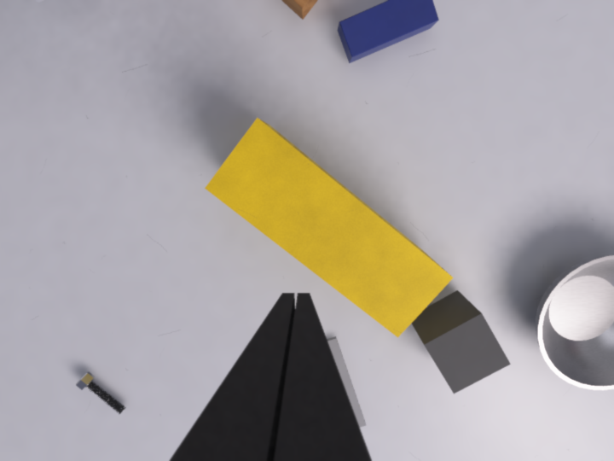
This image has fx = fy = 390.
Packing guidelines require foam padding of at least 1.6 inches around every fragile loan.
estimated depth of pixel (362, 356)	13 inches
